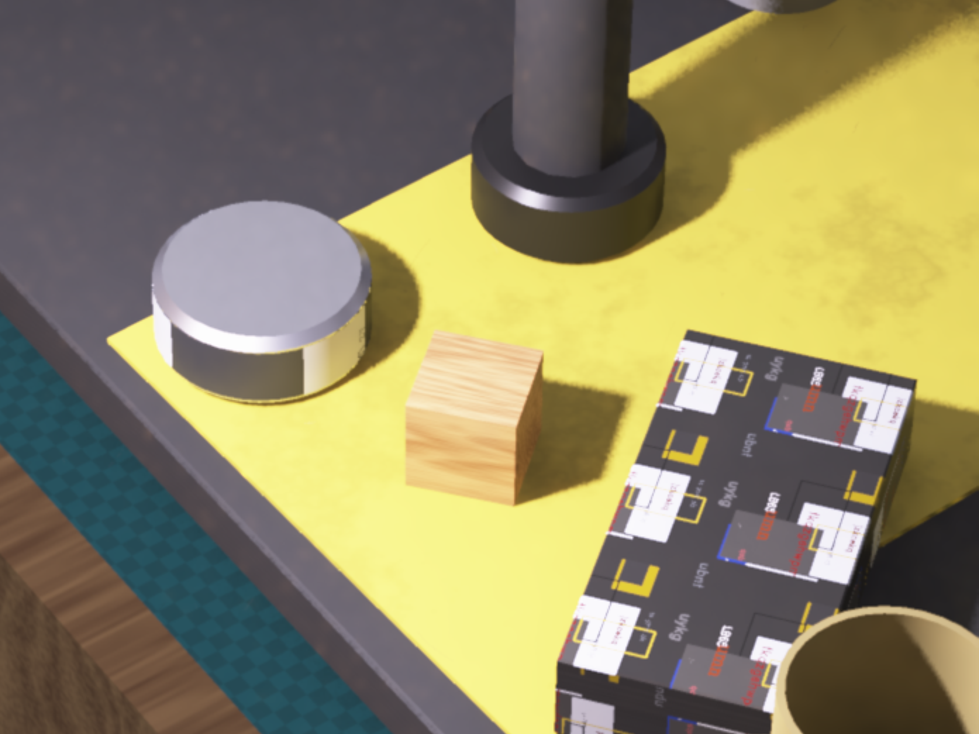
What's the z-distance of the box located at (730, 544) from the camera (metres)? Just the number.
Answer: 1.61
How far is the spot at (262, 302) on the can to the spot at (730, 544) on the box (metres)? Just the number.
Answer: 0.22
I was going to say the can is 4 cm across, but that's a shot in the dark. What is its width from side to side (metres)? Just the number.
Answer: 0.08
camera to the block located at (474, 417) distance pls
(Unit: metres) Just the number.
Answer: 1.65
